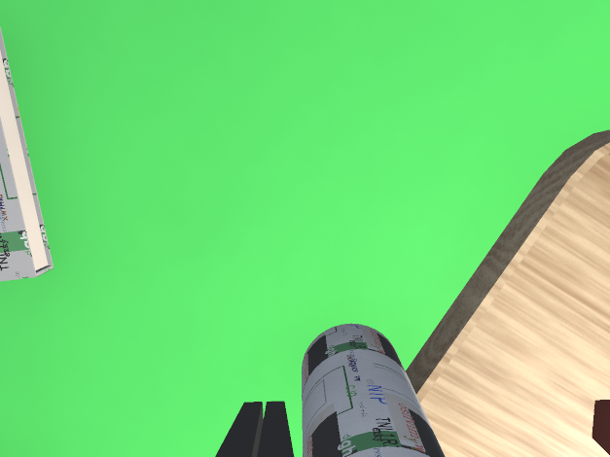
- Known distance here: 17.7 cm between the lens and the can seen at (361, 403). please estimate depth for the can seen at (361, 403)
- 17.7 cm
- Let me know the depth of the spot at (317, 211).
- around 24.7 cm
